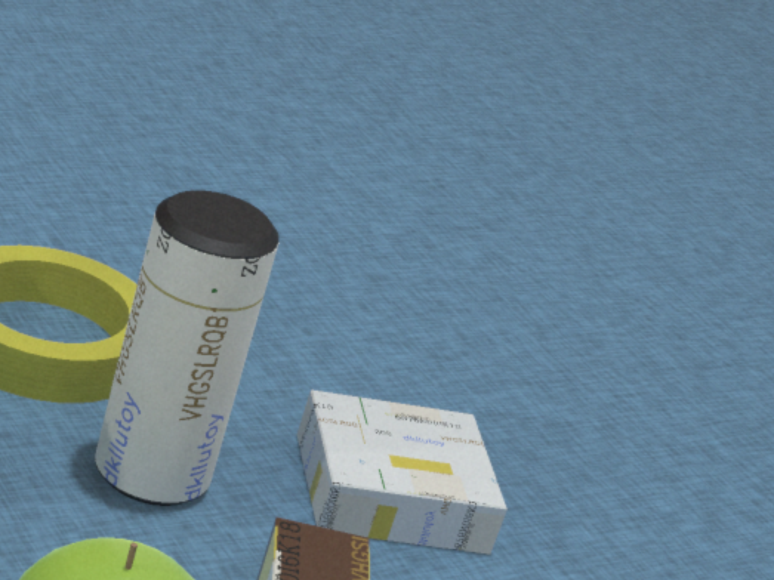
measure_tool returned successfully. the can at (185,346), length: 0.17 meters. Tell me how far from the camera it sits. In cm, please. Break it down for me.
True size ~ 17.0 cm (given)
Edges: (147, 503), (225, 193)
Apparent size = sqrt((225 - 147)**2 + (503 - 193)**2) = 320 px
Focal length ~ 1960 px
Distance from the camera = focal length * true size / apparent size = 1960 * 17.0 / 320 = 104.1 cm
